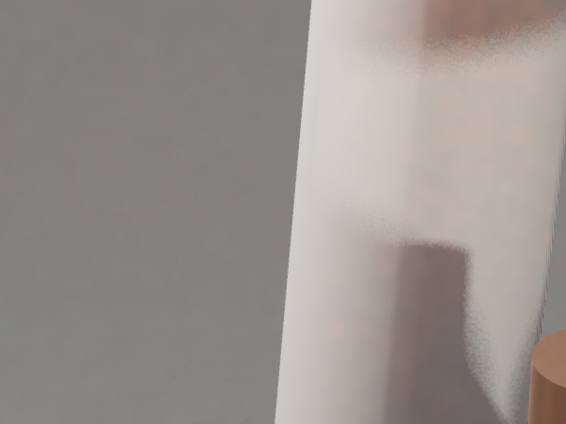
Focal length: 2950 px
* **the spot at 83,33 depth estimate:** 139.1 inches.
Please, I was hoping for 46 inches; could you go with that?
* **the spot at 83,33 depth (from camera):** 139.1 inches.
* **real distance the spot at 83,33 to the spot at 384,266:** 110.3 inches.
